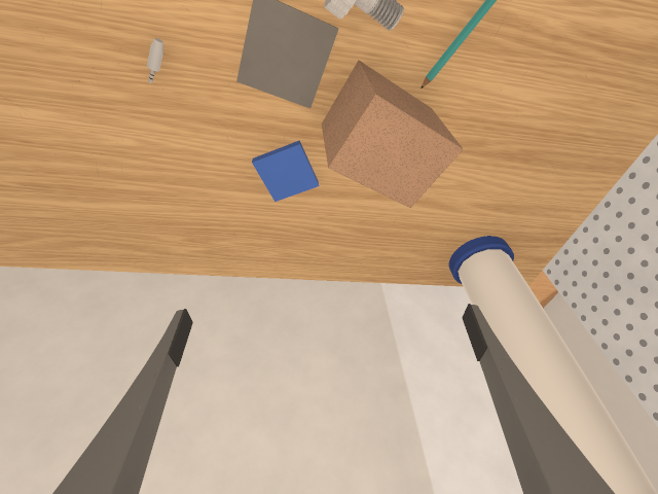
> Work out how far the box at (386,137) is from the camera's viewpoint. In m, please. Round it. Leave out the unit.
0.27
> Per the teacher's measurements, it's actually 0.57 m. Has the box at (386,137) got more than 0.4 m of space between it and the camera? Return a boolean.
True
